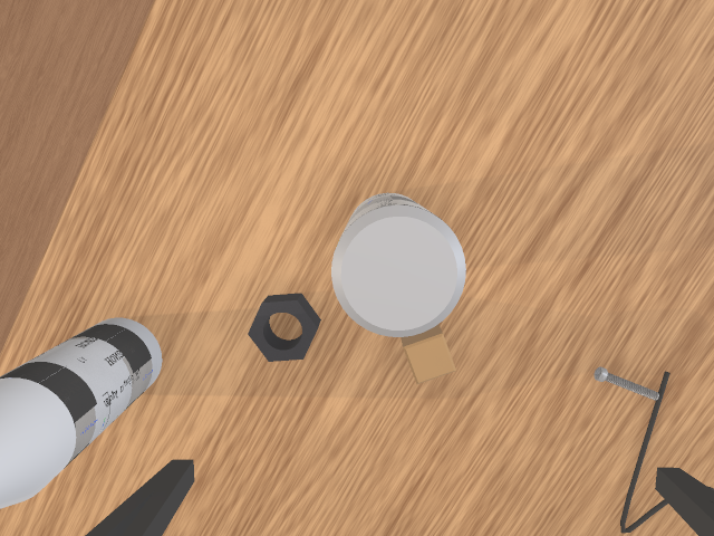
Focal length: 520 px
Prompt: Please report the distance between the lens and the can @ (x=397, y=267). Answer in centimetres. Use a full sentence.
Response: The camera is separated from the can @ (x=397, y=267) by 19.8cm.

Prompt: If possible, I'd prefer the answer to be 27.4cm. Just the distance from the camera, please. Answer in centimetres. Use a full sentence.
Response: The depth at the can @ (x=397, y=267) is 19.8cm.

